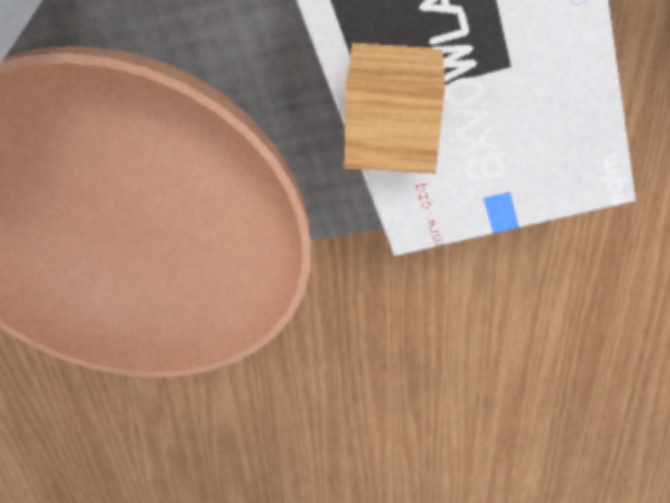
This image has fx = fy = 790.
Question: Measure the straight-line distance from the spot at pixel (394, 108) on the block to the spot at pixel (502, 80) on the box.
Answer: 36 millimeters

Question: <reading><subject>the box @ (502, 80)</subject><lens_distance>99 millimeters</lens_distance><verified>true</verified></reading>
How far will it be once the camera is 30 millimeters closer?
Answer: 69 millimeters

